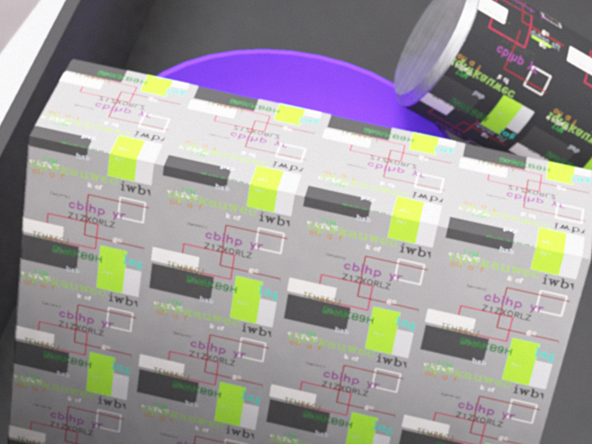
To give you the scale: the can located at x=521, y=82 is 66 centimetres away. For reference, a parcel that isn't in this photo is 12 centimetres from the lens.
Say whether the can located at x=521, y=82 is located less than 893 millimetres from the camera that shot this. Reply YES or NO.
YES
